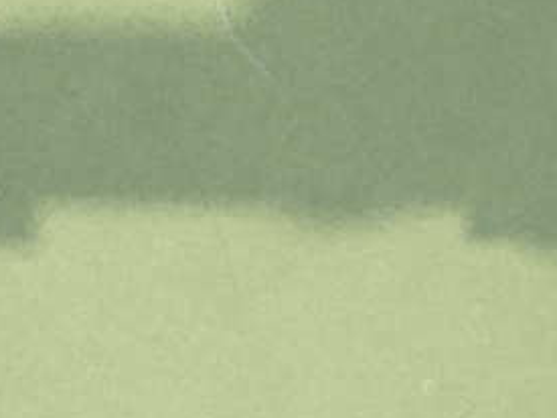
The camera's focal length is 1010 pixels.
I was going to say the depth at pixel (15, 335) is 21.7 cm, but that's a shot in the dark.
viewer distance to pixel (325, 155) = 19.9 cm
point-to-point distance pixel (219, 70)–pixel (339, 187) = 3.3 cm
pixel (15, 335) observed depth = 20.3 cm
